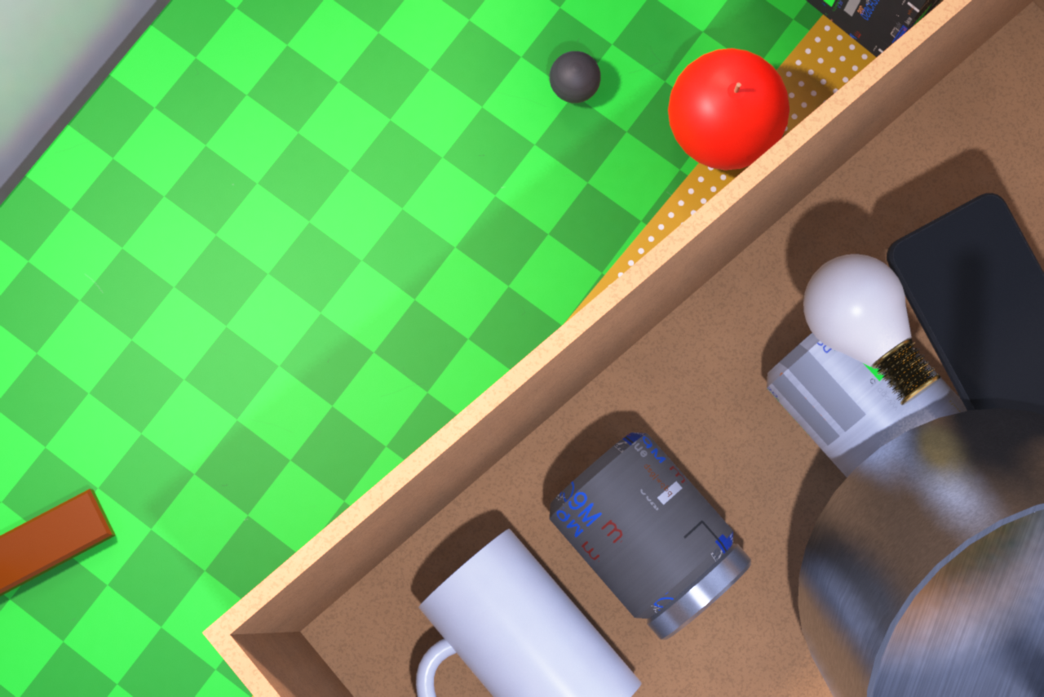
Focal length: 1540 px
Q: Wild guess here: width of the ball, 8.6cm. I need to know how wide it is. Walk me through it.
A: Distance from the camera: about 91.7 cm
Opposite edges: (556, 95), (593, 58)
Apparent size = sqrt((593 - 556)^2 + (95 - 58)^2) = 52 px
Real size = distance from the camera * apparent size / focal length = 91.7 * 52 / 1540 = 3.1 cm
